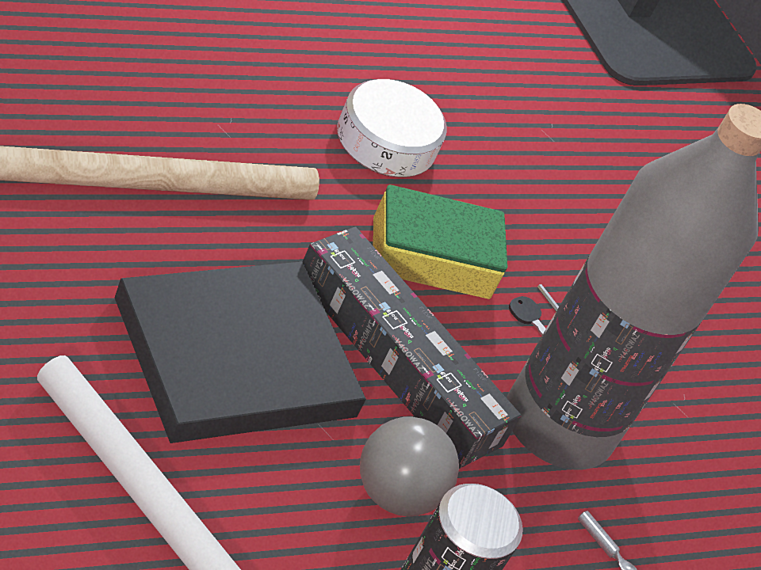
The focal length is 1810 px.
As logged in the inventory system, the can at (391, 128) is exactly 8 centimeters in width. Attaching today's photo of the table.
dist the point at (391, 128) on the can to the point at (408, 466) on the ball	34 centimeters
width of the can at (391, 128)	8 centimeters
